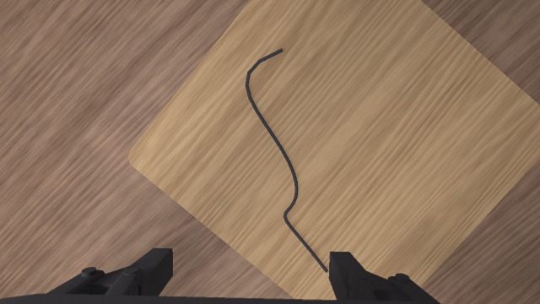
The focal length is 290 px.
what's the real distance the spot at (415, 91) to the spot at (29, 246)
0.598 m

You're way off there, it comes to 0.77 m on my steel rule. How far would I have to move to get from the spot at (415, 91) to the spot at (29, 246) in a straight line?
0.77 m

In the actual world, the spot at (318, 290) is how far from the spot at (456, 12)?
0.556 m

